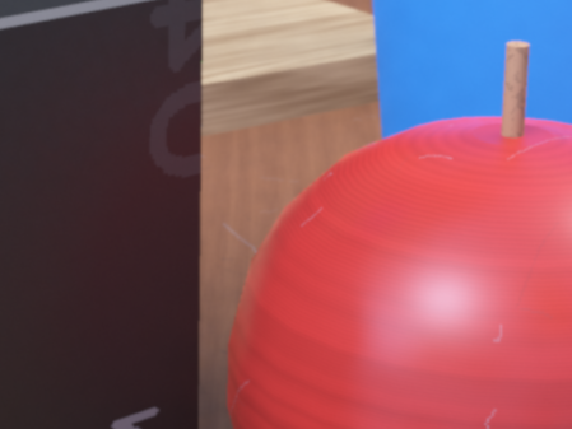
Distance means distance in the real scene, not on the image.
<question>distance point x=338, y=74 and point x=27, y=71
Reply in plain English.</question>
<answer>Between point x=338, y=74 and point x=27, y=71, the distance is 24 cm.</answer>
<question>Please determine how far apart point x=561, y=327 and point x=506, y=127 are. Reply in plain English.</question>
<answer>As the crow flies, point x=561, y=327 to point x=506, y=127 is 3 cm.</answer>
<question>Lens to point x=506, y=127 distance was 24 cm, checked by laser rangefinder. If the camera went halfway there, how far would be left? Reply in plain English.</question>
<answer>It works out to 12 cm.</answer>
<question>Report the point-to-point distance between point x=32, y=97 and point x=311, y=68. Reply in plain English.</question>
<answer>Going straight from point x=32, y=97 to point x=311, y=68 covers 22 cm.</answer>
